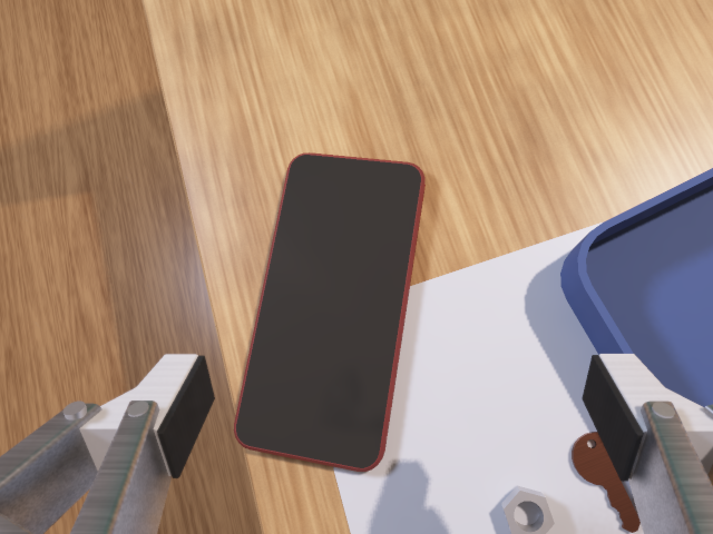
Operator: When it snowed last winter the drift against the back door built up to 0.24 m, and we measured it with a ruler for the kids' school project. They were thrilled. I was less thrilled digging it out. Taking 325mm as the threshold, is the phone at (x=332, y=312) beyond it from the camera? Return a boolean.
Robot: false
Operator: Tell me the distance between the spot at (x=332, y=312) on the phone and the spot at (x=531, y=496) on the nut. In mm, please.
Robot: 125
